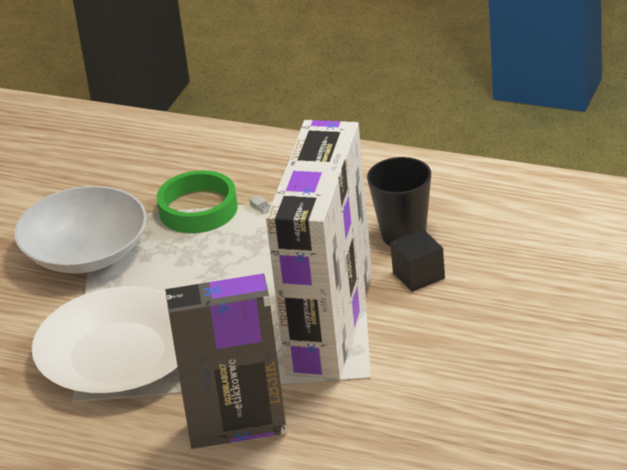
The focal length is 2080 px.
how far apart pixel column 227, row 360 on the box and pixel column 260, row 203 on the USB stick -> 1.3 feet
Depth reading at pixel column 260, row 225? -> 7.7 feet
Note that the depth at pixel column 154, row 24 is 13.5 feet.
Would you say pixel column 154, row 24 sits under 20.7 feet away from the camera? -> yes
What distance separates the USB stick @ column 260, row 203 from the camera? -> 7.8 feet
